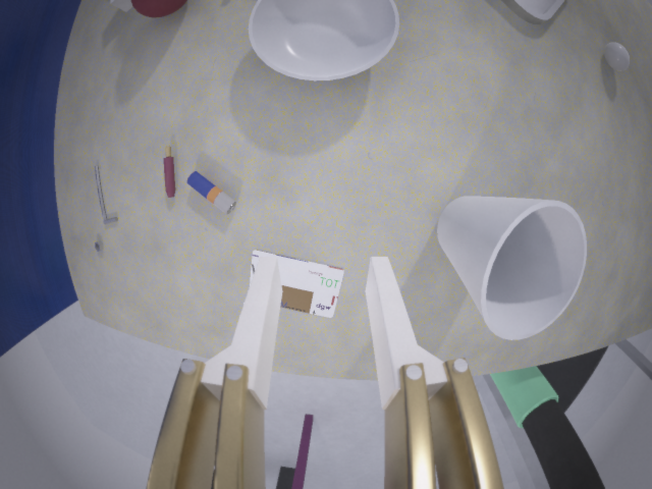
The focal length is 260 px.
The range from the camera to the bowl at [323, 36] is 0.165 m.
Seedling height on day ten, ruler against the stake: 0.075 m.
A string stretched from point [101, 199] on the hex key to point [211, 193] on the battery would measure 0.176 m.
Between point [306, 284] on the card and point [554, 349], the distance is 0.372 m.
